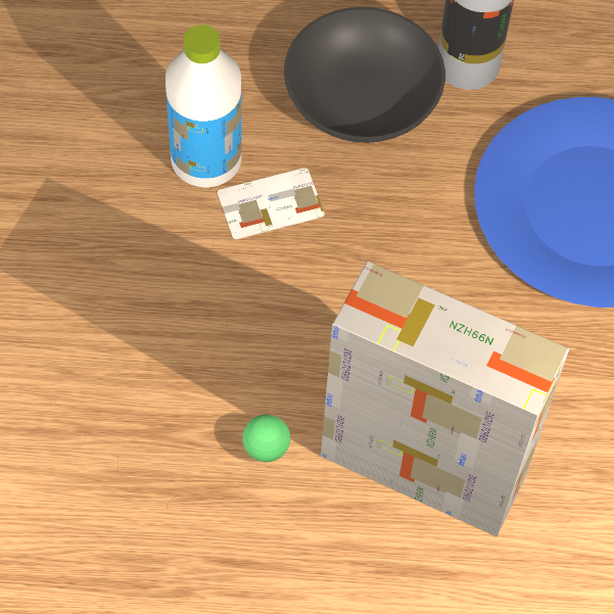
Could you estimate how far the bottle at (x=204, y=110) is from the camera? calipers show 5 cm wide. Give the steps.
Actual size ≈ 5.0 cm, as given
Edge pixels: (167, 106), (240, 105)
Apparent size = √((240 - 167)² + (106 - 105)²) = 73 px
Focal length ≈ 1820 px
Depth = focal length × actual size / apparent size = 1820 × 5.0 / 73 = 124.7 cm
